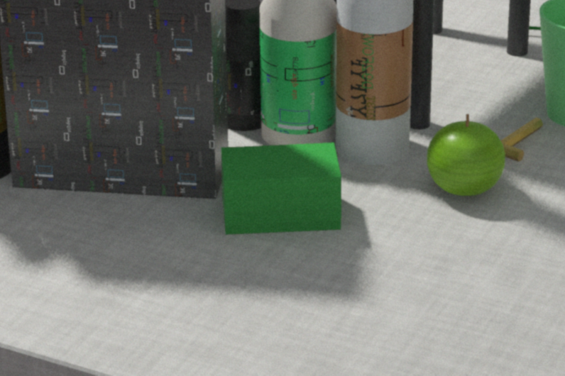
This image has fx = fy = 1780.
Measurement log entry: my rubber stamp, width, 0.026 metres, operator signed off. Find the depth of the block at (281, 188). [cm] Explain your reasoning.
Real span ≈ 8.8 cm
Edges: (222, 190), (341, 186)
Span in pixels = √((341 - 222)² + (190 - 186)²) = 119 px
Depth = focal length × real span / span in pixels = 1780 × 8.8 / 119 = 131.6 cm
